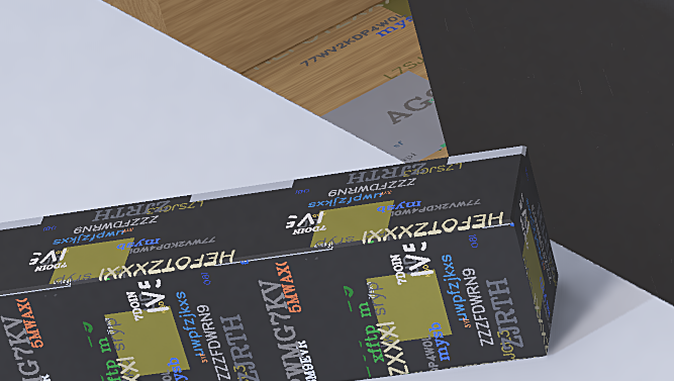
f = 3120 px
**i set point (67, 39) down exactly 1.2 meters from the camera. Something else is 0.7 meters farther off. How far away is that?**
1.9 meters

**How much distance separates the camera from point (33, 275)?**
0.94 meters

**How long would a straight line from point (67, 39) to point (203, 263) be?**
0.297 meters

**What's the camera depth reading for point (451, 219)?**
0.908 meters

